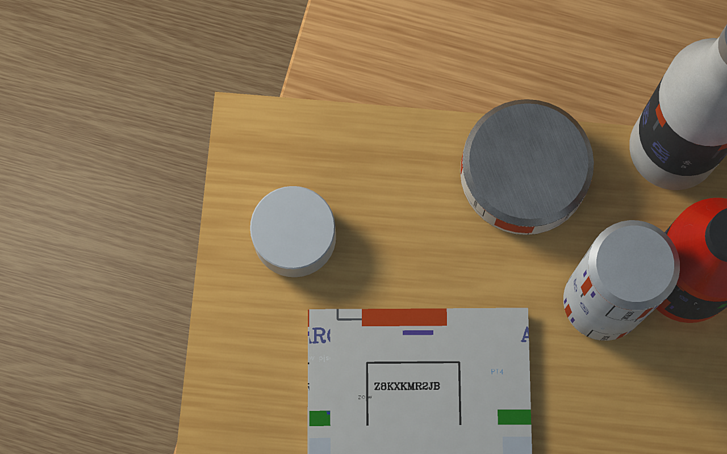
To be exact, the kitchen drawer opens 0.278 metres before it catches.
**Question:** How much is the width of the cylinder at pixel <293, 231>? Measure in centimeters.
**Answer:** 5.4 cm

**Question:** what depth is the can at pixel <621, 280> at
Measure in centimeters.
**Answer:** 95.5 cm

